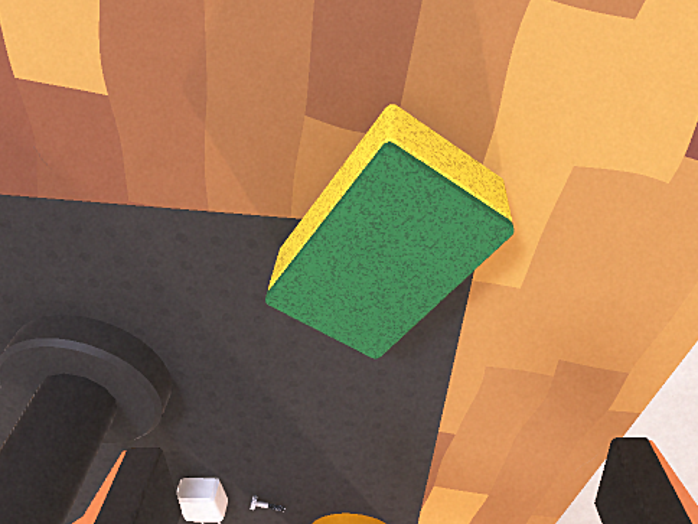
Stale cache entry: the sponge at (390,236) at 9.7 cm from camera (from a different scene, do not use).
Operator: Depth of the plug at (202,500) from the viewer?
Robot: I'd say 39 cm.
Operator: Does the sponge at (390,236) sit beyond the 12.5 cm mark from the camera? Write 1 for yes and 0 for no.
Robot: 1
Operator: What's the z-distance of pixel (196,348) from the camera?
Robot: The camera is 32.1 cm from pixel (196,348).
